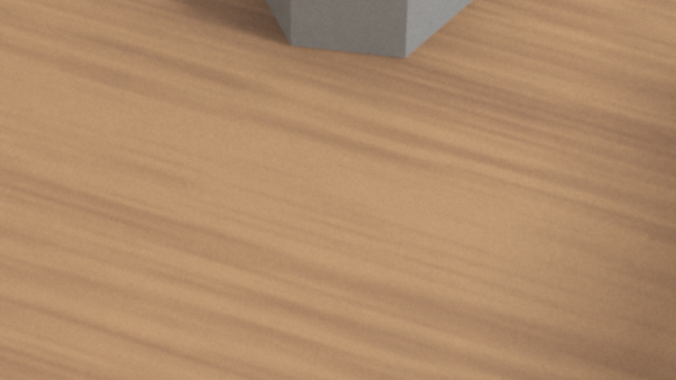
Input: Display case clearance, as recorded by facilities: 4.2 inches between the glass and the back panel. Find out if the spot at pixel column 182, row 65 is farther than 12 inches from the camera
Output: yes
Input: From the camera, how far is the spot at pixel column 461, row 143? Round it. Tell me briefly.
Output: Close to 19 inches.
